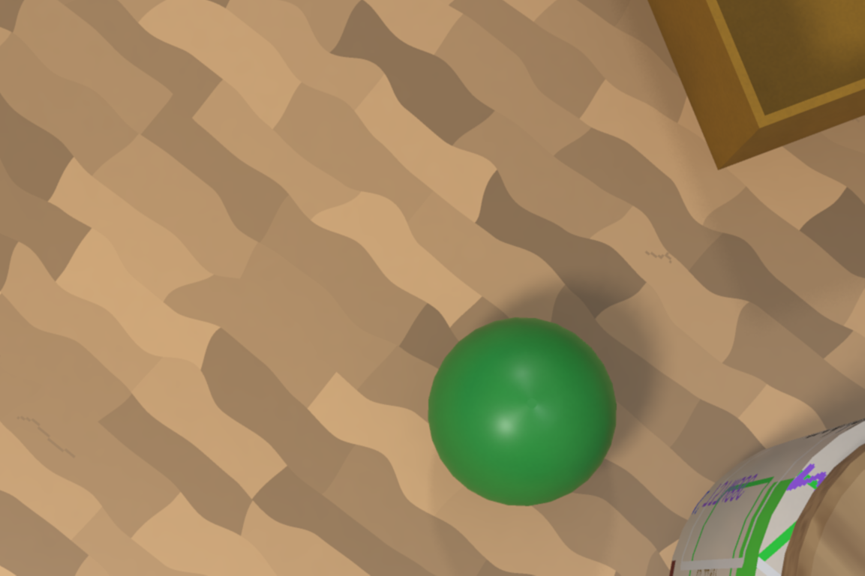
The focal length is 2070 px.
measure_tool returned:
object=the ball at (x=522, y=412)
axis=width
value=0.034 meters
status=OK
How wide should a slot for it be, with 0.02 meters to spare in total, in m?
0.054 meters

